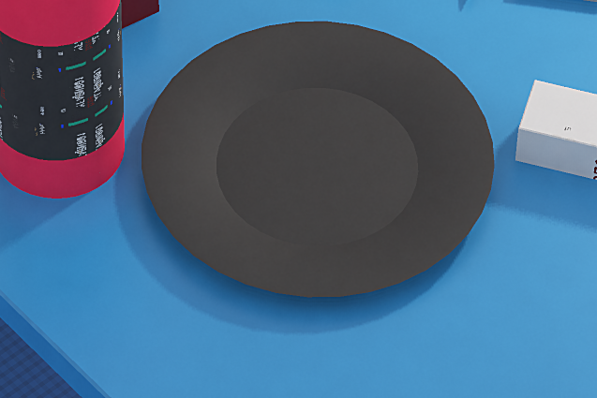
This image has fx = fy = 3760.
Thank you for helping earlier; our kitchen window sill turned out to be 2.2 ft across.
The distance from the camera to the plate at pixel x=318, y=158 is 8.1 ft.
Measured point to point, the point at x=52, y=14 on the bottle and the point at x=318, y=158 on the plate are 0.8 ft apart.
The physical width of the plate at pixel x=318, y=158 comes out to 0.8 ft.
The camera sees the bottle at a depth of 7.6 ft.
